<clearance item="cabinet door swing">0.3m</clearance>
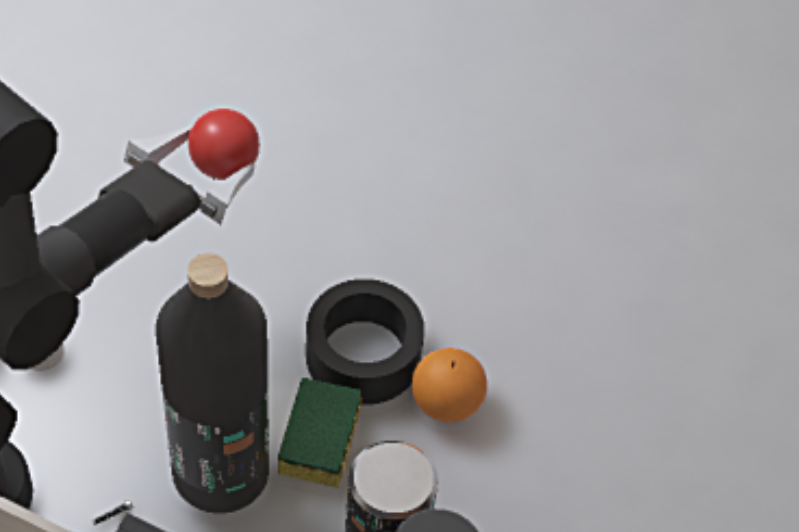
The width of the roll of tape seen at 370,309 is 0.1m.
